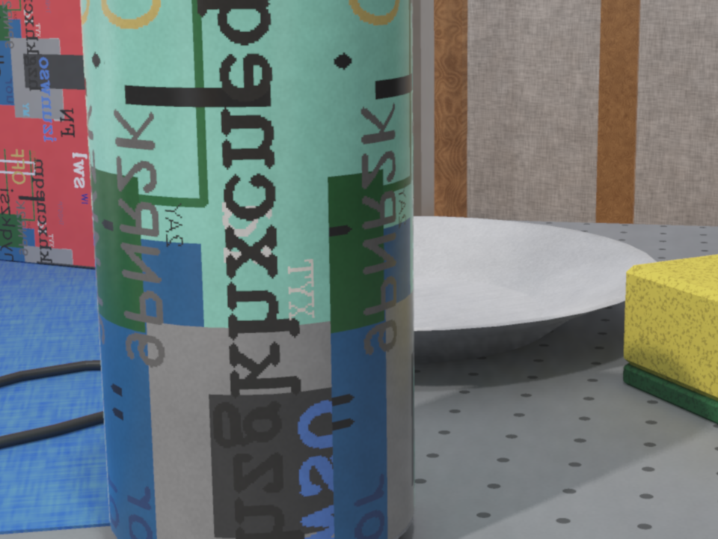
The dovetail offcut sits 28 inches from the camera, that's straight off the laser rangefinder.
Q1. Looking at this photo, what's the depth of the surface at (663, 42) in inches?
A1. 156 inches

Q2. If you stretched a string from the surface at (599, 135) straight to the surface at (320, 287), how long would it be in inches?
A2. 84 inches

